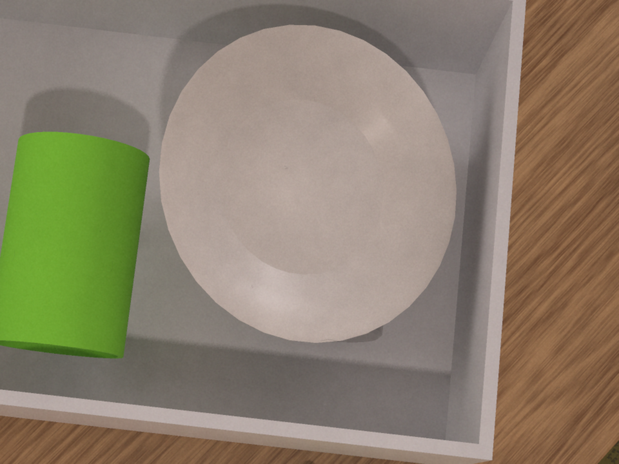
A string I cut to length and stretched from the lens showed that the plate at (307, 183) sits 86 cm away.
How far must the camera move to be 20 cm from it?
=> 66 cm.
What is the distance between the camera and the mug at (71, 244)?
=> 83.3 cm.
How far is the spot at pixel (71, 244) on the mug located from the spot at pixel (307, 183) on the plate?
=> 17.4 cm.
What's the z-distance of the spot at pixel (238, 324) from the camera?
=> 97.1 cm.
